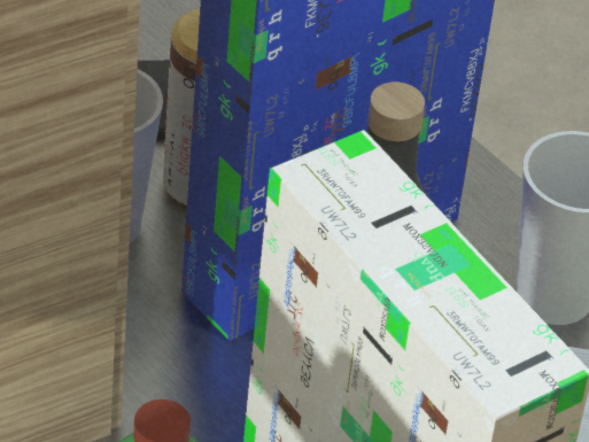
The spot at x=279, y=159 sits 154 cm from the camera.
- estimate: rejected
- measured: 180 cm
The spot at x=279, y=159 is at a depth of 180 cm.
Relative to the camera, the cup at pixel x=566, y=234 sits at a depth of 186 cm.
